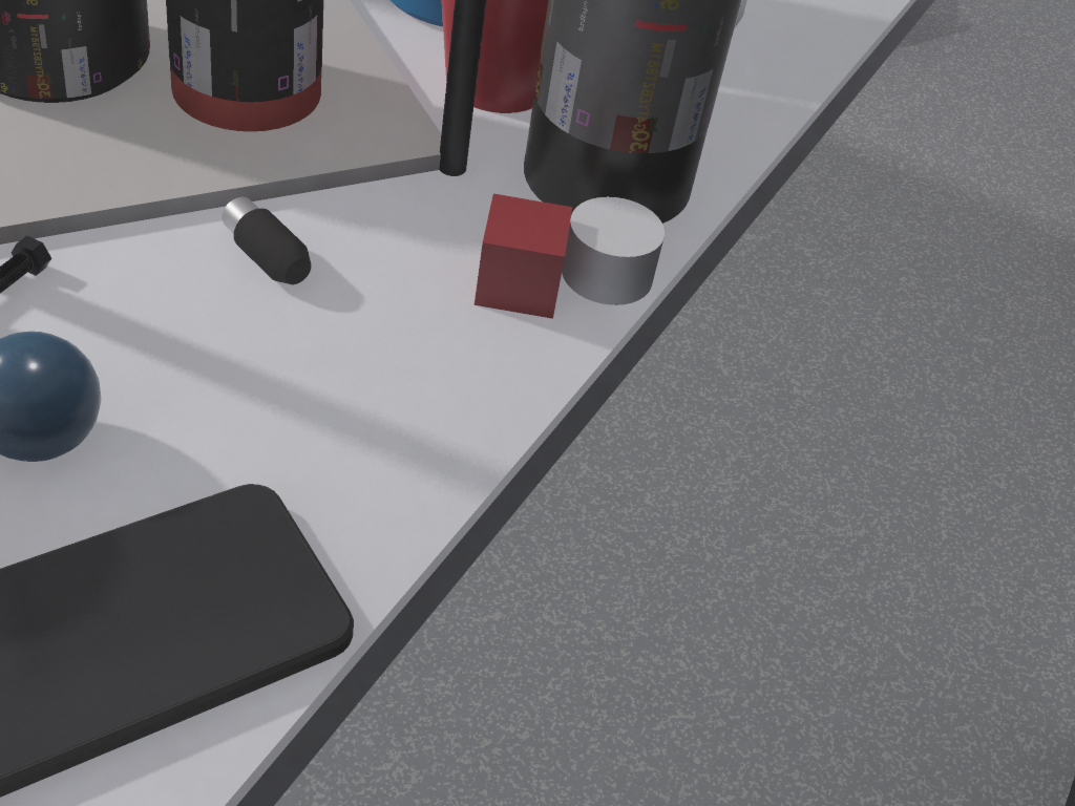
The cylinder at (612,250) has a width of 1.4 inches.
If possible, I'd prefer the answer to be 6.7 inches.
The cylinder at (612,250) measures 1.4 inches across.
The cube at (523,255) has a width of 1.2 inches.
